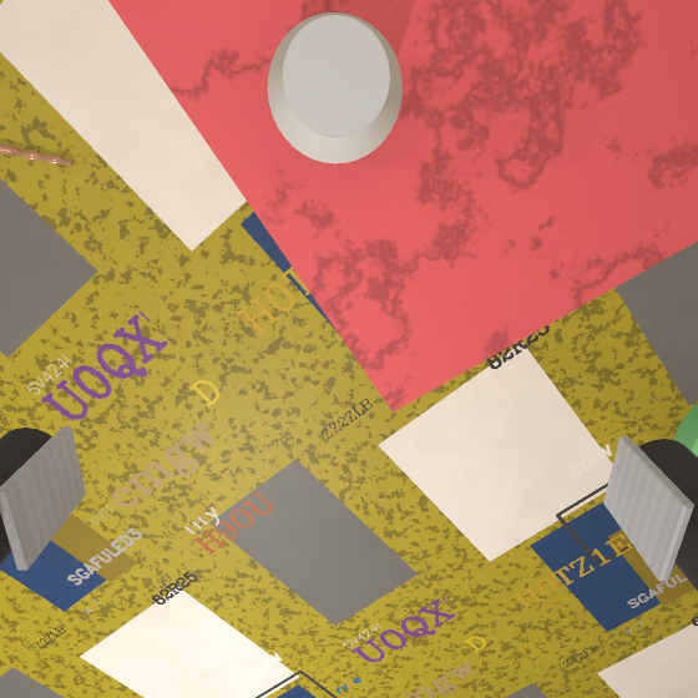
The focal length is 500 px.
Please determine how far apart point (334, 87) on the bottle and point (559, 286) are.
Close to 0.21 metres.
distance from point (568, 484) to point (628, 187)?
~0.2 metres
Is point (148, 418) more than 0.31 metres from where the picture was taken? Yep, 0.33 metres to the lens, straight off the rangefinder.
Yes.
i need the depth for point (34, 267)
The depth is 0.29 metres.
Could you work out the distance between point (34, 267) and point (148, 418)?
It comes to 0.11 metres.
